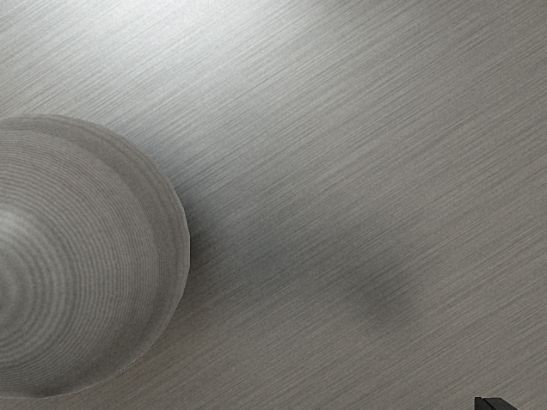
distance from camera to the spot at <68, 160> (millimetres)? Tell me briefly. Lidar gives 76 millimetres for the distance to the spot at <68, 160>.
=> It's 76 millimetres away.
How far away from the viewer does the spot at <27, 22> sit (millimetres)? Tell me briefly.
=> That's 113 millimetres.
